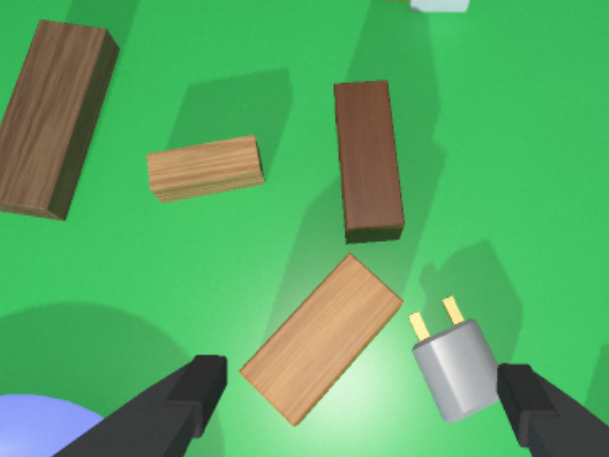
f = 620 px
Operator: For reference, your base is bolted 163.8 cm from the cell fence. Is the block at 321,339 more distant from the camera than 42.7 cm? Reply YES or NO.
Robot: NO
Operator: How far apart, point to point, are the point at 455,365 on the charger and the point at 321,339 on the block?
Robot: about 7.6 cm
